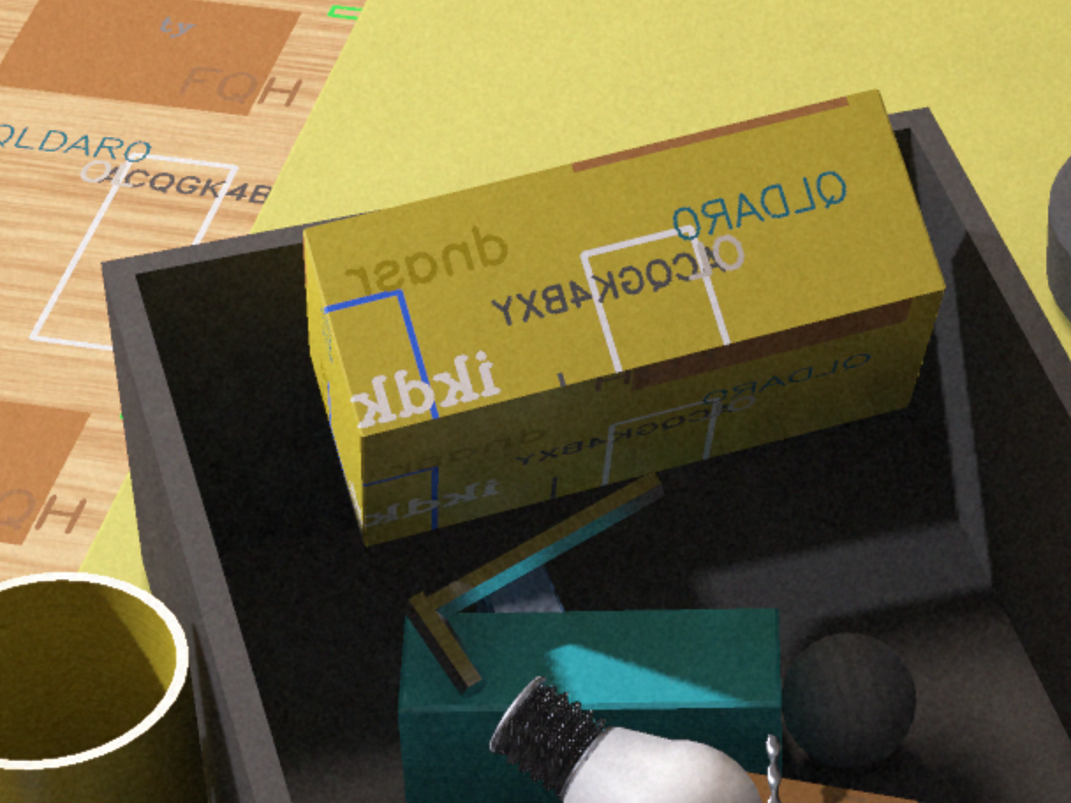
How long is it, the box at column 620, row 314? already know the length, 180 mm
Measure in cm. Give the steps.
Actual size = 18.0 cm (from the question)
So the length is 18.0 cm.
